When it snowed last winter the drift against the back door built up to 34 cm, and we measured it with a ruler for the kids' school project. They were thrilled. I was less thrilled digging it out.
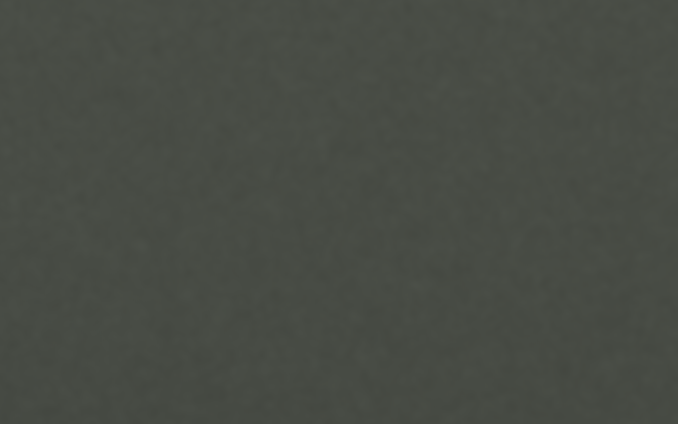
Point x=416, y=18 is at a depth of 42 cm.
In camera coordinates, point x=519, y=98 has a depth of 43 cm.
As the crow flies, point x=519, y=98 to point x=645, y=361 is 9 cm.
